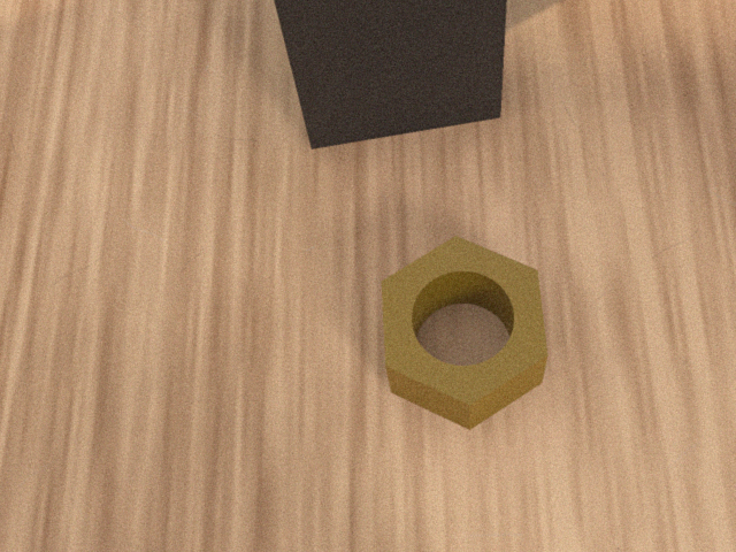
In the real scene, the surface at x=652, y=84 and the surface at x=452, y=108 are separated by 59 millimetres, point to point.
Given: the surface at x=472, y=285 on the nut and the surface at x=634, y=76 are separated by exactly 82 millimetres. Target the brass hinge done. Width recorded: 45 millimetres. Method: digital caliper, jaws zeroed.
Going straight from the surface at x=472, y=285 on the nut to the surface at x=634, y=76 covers 82 millimetres.
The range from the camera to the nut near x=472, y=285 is 258 millimetres.
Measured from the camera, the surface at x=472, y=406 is 239 millimetres away.
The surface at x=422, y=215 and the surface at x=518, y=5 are 73 millimetres apart.
